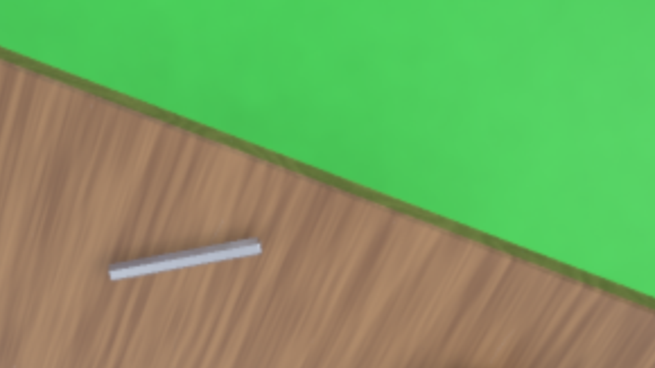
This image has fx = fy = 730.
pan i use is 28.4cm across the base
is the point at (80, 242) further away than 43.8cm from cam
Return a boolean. false
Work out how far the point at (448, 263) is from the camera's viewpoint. 37.3cm
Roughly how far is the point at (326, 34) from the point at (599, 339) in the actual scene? 67.3cm
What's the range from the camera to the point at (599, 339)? 38.7cm
